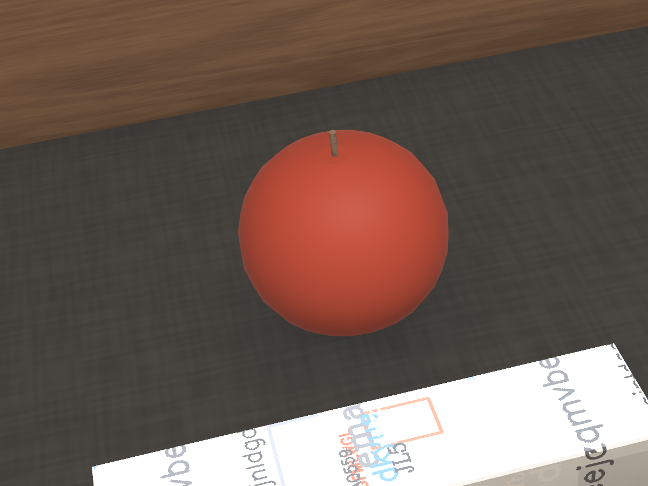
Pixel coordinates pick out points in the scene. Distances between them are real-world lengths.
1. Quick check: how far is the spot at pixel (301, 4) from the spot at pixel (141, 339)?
196 mm
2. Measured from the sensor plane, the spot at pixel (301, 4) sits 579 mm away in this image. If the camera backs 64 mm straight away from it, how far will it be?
643 mm
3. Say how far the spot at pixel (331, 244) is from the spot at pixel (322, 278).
13 mm
